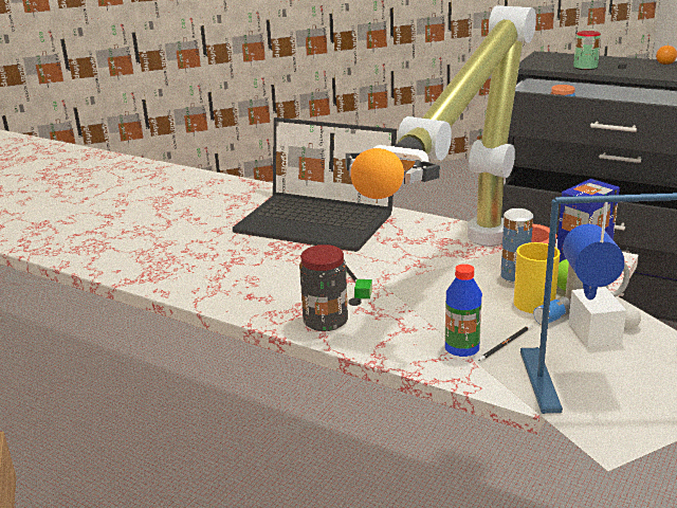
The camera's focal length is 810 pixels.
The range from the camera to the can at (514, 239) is 1.493m.
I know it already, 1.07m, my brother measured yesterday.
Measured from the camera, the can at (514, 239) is 1.07m away.
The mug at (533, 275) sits 1.005m from the camera.
